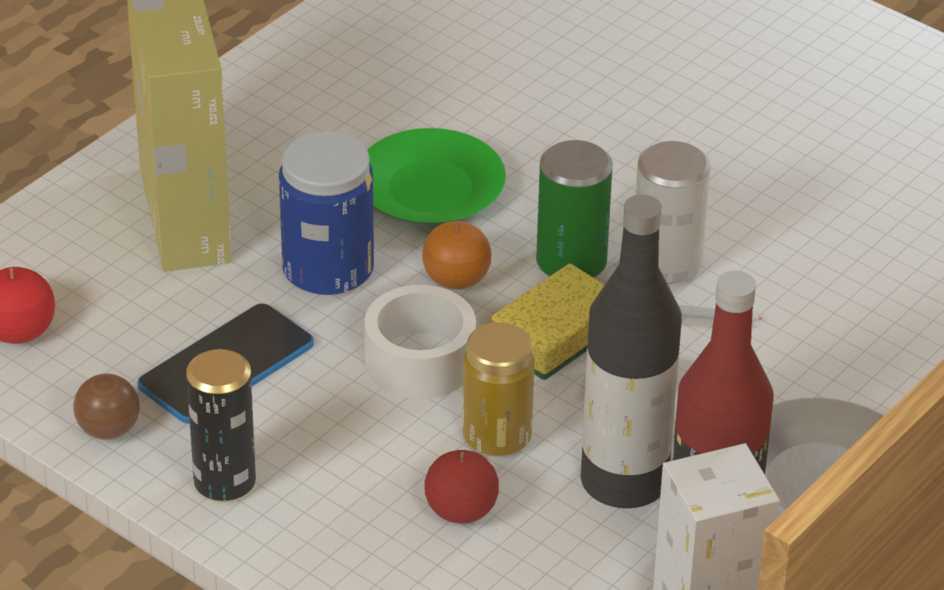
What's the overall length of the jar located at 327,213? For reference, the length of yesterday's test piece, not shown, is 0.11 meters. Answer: 0.15 meters
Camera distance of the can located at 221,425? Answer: 2.46 meters
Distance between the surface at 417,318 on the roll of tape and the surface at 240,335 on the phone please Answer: 0.16 meters
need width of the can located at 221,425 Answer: 0.05 meters
